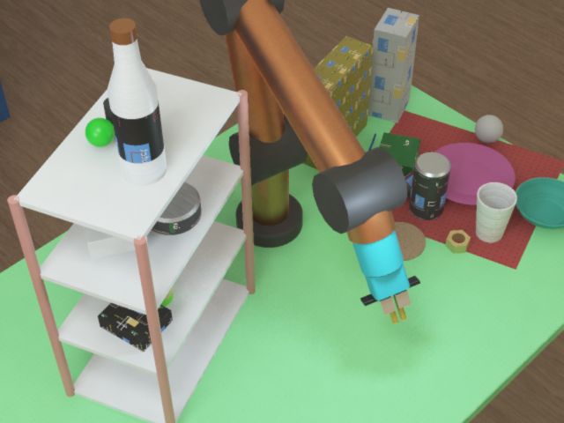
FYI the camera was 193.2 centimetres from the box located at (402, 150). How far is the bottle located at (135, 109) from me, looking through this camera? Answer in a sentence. The camera is separated from the bottle located at (135, 109) by 117.8 centimetres.
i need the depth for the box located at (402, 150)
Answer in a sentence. The camera sees the box located at (402, 150) at a depth of 193.2 centimetres.
